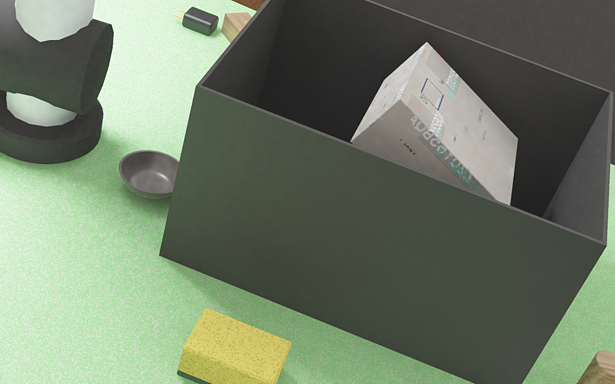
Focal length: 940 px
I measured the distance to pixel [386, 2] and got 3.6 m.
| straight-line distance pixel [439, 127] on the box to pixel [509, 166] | 0.125 m |
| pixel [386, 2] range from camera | 3.6 m |
